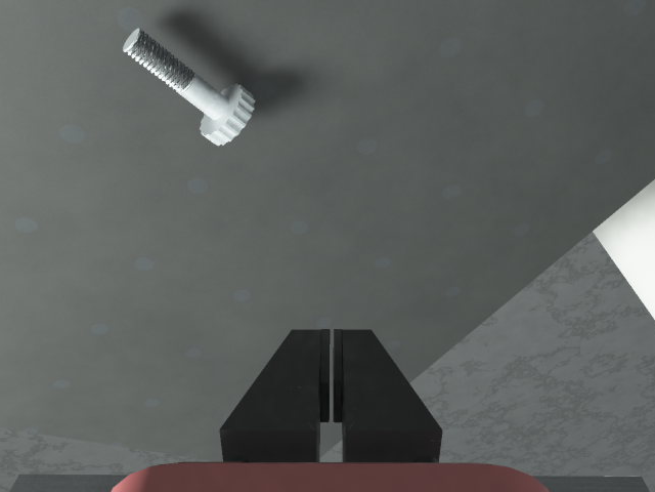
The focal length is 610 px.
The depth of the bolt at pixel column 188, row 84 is 9 in.
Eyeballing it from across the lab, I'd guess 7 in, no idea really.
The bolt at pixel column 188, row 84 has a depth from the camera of 9 in.
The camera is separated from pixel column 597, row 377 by 89 in.
